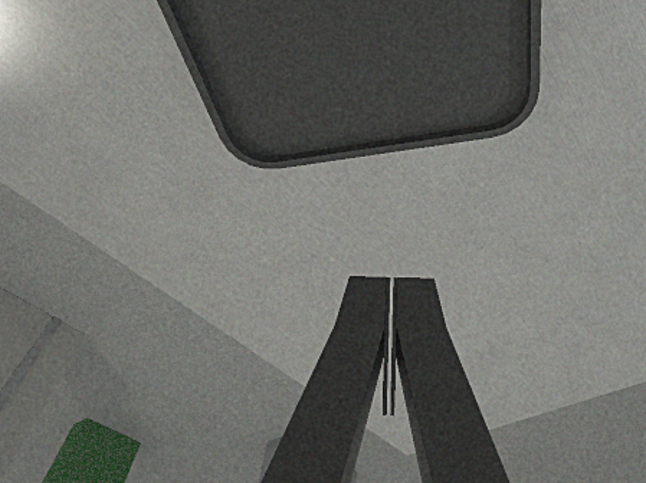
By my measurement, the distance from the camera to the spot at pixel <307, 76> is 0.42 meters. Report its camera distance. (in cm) 42
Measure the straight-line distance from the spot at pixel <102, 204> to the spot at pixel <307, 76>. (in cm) 29.5
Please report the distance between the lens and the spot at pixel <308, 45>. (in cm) 39.9
